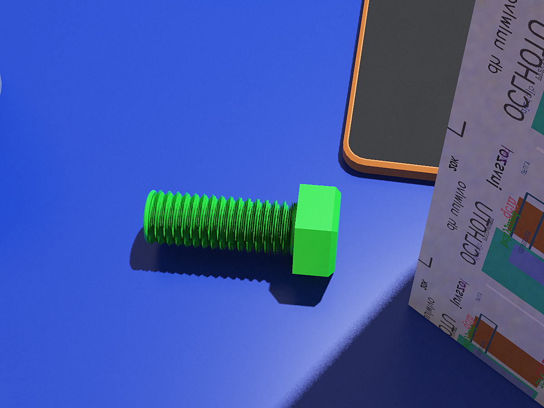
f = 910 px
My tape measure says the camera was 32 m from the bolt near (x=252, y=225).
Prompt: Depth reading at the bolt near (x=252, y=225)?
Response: It looks closer to 32 centimetres, so I'd double-check that 32 m.

